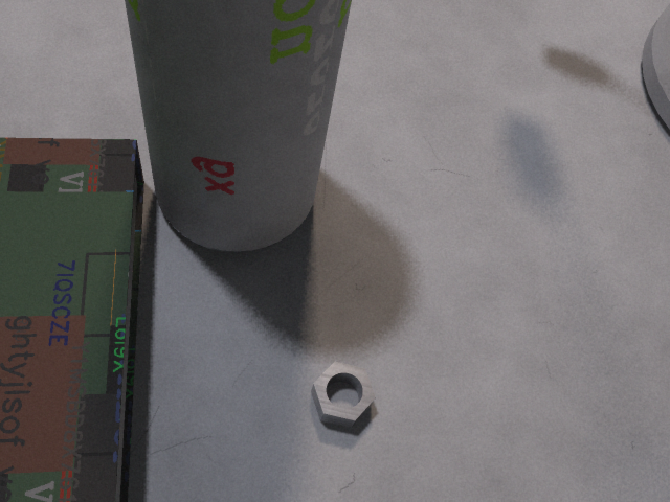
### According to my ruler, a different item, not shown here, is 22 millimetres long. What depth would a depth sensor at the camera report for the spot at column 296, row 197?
about 227 millimetres

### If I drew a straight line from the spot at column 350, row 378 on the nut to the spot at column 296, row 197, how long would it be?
about 56 millimetres

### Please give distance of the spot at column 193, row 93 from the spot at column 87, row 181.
about 64 millimetres

